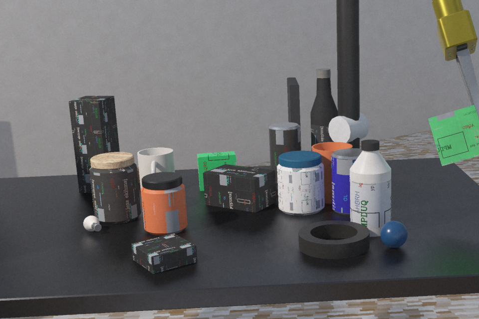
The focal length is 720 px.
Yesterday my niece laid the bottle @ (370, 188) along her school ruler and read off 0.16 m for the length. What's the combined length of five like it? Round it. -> That comes to 0.8 m.
